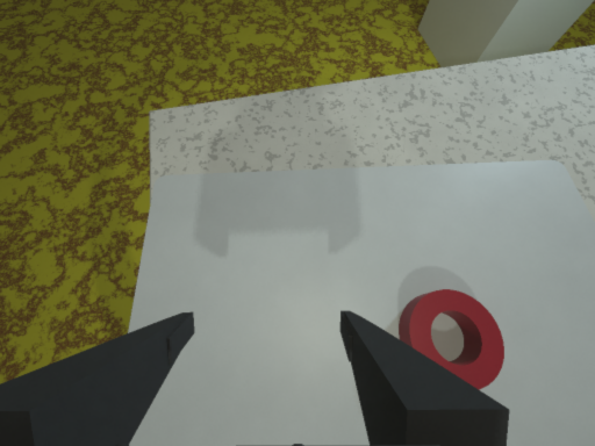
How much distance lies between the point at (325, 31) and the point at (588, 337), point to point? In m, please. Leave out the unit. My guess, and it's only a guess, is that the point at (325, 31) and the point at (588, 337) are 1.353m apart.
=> 1.683
